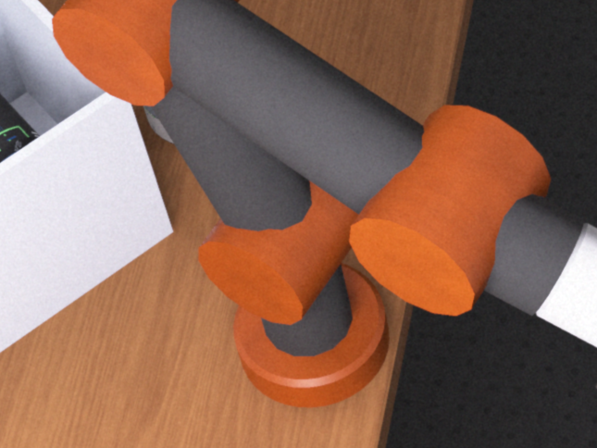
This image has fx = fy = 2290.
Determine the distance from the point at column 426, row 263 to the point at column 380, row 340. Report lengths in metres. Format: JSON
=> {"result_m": 0.32}
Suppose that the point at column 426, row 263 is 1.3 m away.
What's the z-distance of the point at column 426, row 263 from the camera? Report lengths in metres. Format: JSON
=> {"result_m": 1.3}
